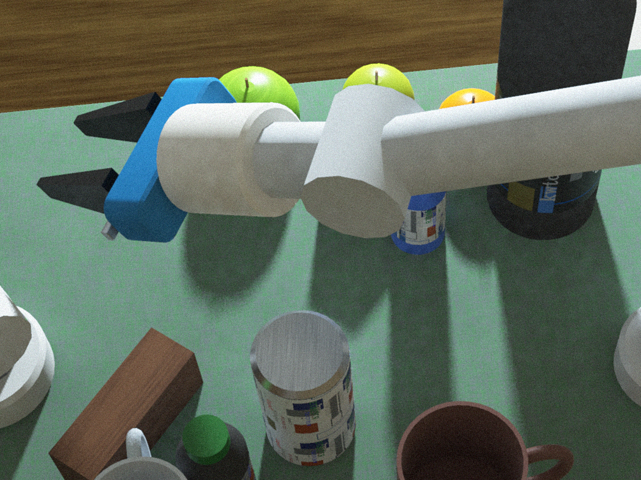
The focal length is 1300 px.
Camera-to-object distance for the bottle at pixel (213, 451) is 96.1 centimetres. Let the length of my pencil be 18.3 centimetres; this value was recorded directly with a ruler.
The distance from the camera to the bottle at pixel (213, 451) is 96.1 centimetres.
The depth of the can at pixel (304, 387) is 95.9 centimetres.
